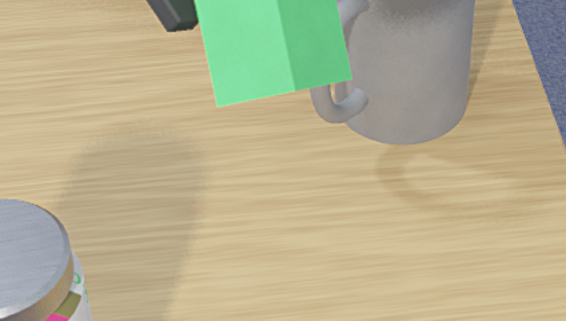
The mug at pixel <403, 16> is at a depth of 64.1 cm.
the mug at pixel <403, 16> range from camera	64.1 cm
